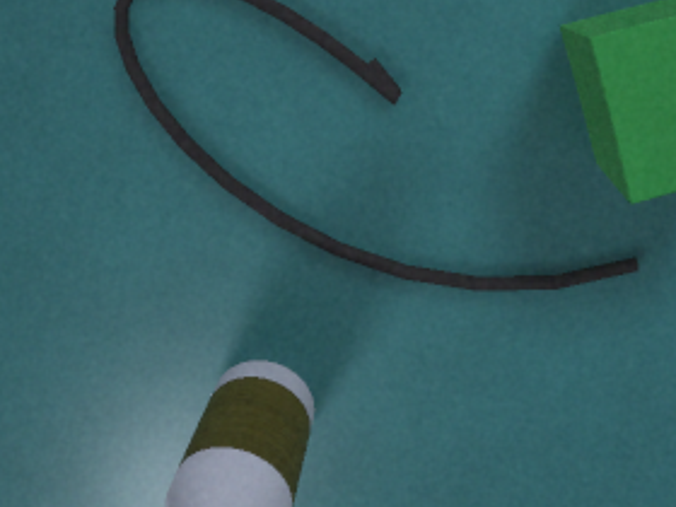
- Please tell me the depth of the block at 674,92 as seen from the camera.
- About 22.7 cm
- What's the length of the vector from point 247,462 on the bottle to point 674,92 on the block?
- About 19.8 cm
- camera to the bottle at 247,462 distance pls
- About 27.5 cm
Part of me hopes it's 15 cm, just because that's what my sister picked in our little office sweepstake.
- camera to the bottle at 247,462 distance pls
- About 27.5 cm
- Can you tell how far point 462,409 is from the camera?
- About 34.3 cm
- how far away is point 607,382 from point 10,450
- About 31 cm
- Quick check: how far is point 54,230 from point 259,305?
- About 10 cm
